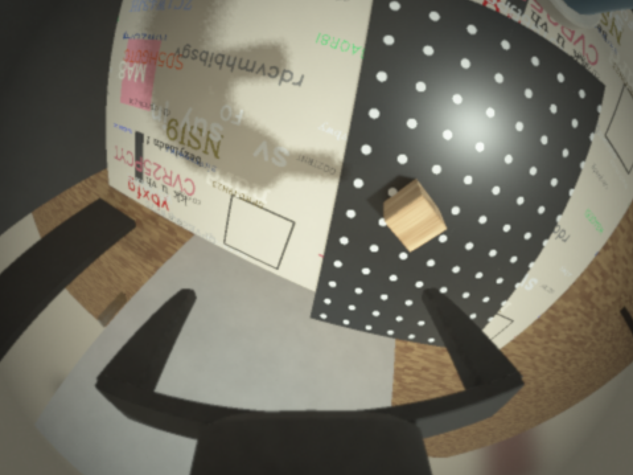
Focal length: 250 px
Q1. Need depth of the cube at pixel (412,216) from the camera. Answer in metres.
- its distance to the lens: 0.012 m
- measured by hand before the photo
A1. That 0.012 m doesn't fit this picture. I'd estimate 0.195 m.

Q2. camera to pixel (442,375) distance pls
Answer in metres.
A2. 1.479 m

